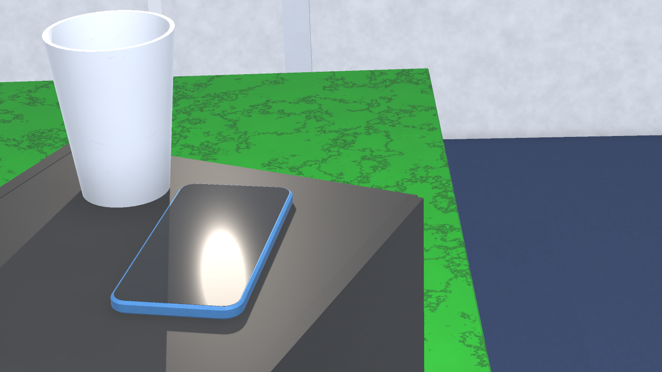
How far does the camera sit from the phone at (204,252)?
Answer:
774 millimetres.
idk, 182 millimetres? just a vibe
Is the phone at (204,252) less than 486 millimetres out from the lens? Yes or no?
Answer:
No.
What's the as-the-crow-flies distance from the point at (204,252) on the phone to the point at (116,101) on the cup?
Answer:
117 millimetres.
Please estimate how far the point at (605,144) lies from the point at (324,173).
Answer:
2564 millimetres.
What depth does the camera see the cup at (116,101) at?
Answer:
813 millimetres.
